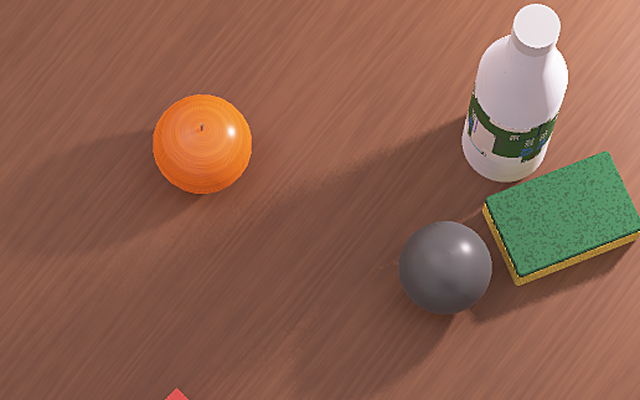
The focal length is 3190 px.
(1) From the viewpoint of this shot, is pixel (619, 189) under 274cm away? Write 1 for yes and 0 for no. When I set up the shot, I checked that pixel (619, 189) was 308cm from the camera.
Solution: 0
